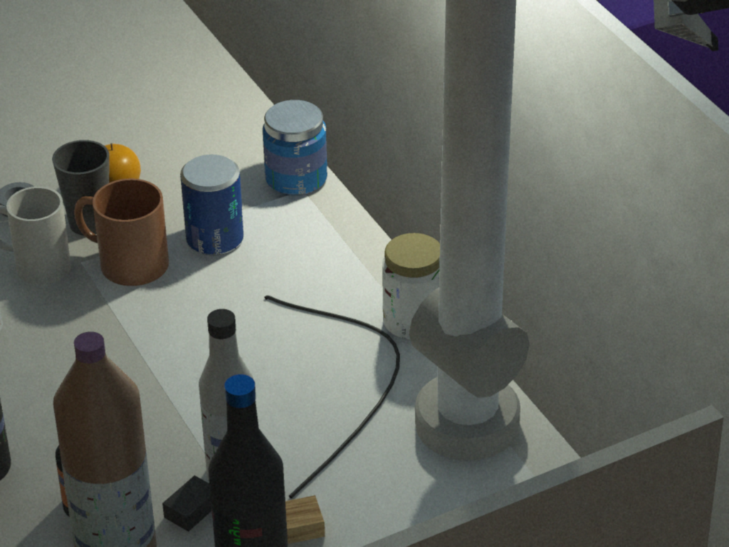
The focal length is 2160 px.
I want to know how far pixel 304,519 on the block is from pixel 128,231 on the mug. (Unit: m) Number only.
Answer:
0.48
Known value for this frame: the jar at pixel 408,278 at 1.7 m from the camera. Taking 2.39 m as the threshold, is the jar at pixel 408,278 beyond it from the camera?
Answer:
no
